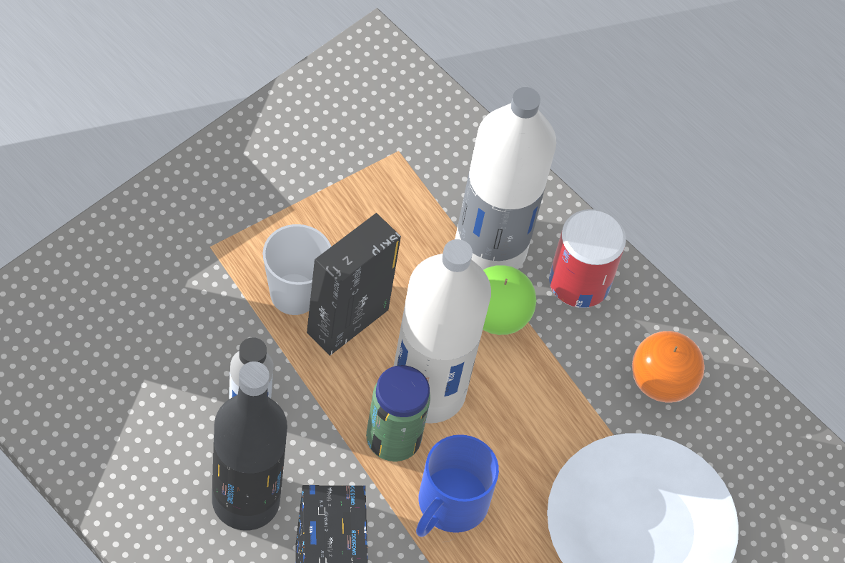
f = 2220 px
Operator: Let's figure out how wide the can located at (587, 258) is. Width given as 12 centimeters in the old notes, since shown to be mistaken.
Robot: 7 centimeters
